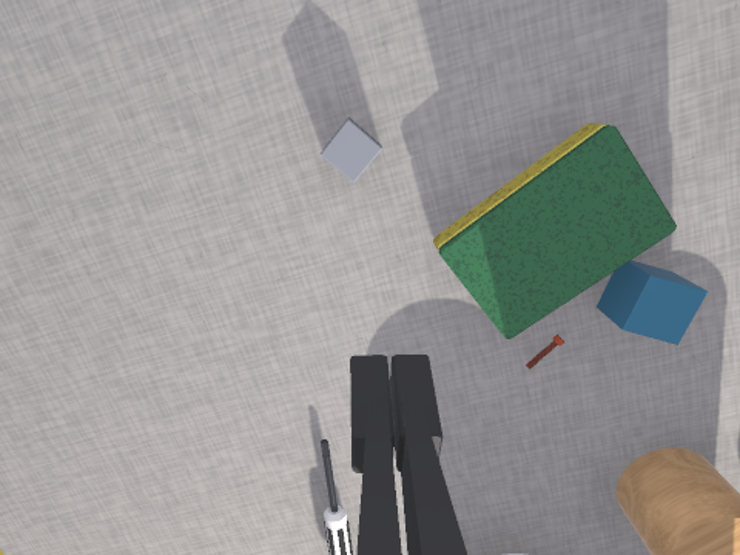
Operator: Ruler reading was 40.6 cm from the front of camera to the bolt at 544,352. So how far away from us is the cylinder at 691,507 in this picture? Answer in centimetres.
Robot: 39.1 cm
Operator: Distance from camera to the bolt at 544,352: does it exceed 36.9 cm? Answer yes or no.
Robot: yes
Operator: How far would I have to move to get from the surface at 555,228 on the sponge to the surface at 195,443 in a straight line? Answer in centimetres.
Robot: 34.1 cm
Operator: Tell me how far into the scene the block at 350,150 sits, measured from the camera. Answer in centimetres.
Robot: 32.7 cm
